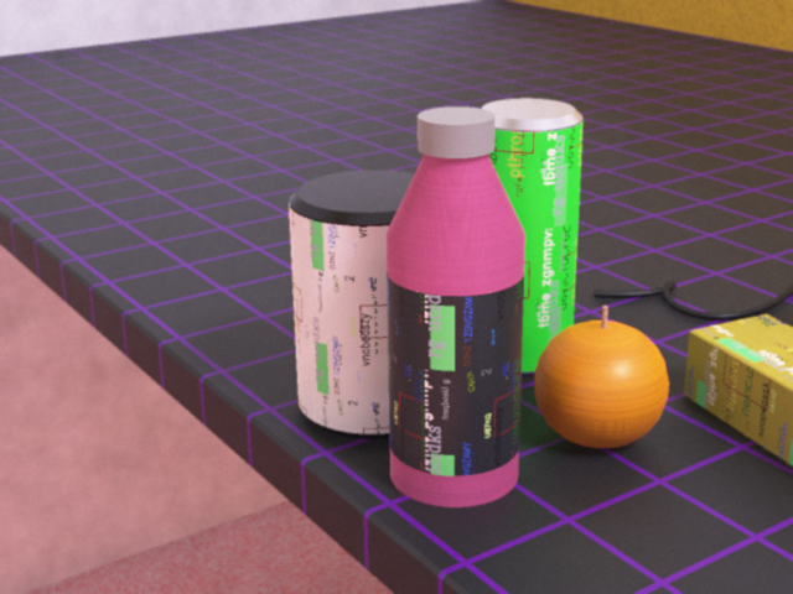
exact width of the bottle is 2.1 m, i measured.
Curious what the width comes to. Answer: It looks closer to 2.1 inches, so I'd double-check that 2.1 m.
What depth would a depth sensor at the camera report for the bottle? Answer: 18.3 inches
